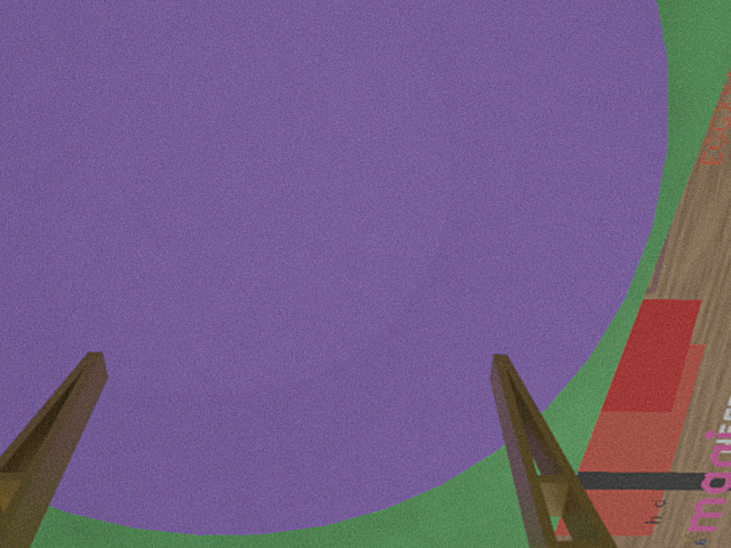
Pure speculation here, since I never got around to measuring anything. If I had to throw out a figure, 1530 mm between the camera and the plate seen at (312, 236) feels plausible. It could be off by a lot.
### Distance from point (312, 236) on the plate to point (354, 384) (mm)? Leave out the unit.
54

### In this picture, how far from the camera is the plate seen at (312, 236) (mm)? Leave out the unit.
212

